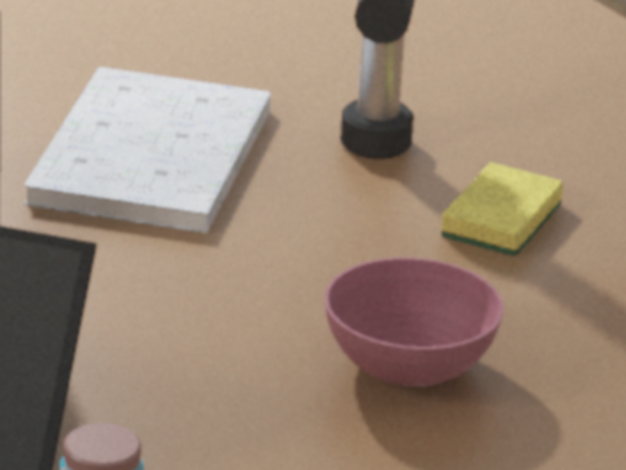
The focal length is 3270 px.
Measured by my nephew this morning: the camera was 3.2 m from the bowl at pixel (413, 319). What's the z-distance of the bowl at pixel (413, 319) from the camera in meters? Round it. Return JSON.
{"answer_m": 3.2}
